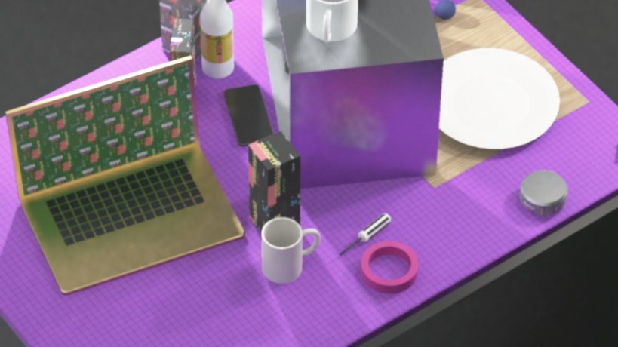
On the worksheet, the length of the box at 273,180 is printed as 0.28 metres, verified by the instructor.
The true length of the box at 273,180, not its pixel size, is 0.28 metres.
